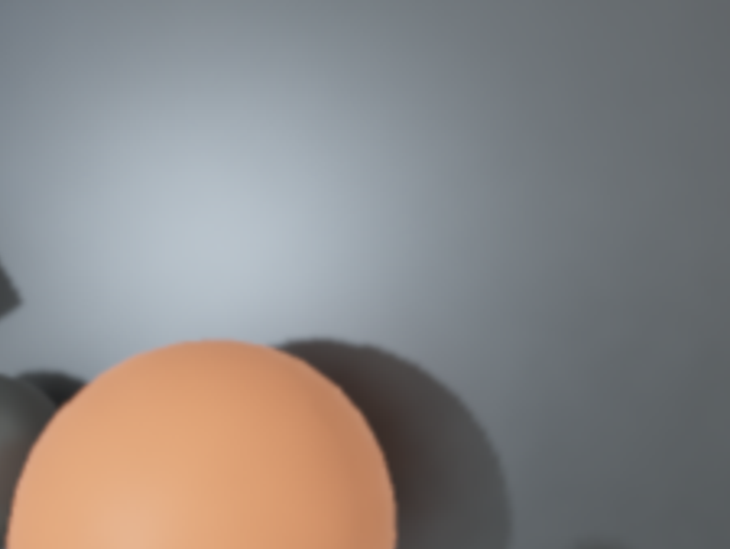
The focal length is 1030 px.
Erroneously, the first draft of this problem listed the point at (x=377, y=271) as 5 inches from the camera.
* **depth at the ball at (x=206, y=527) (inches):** 7
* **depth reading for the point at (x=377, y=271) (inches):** 9
